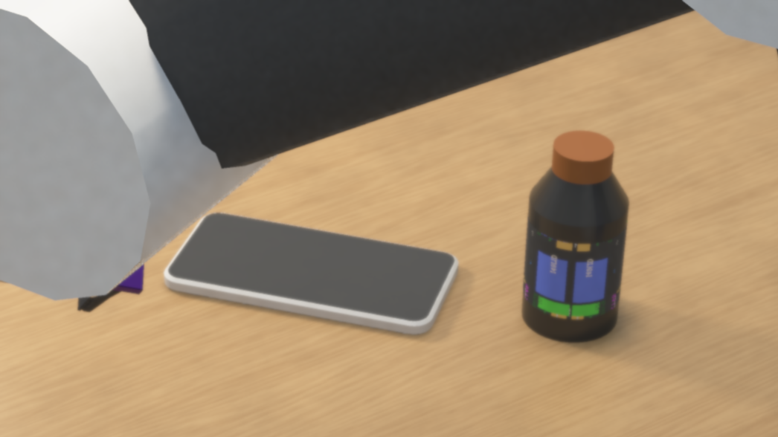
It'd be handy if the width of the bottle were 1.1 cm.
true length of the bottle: 10.9 cm
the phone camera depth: 98.6 cm
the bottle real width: 4.9 cm
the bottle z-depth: 92.3 cm
